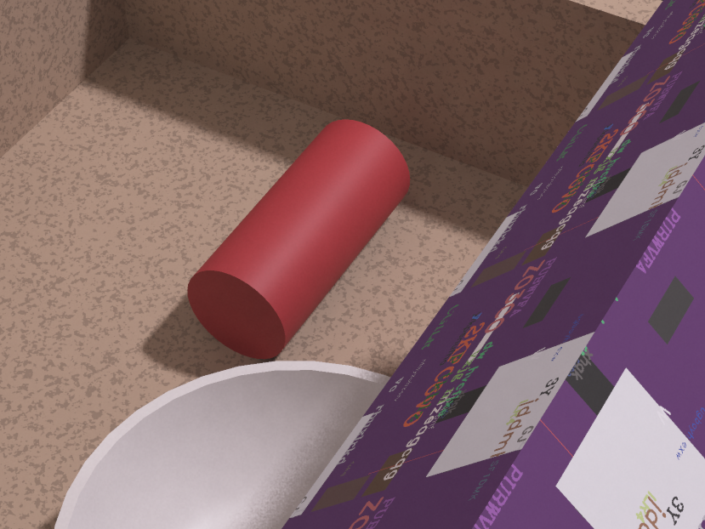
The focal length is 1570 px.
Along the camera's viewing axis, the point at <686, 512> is 20.5cm out.
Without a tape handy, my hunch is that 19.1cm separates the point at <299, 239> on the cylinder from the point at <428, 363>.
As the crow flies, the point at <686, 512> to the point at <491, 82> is 26.8cm.
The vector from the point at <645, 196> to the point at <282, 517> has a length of 18.4cm.
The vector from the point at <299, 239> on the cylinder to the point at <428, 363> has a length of 18.3cm.
